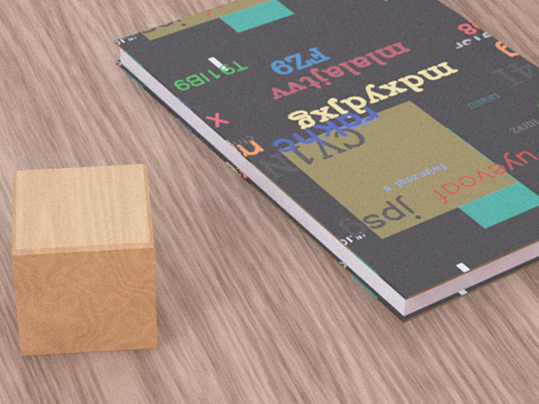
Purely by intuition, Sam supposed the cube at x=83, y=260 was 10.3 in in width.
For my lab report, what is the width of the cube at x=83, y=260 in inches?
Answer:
1.7
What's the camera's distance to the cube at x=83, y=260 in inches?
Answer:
20.9
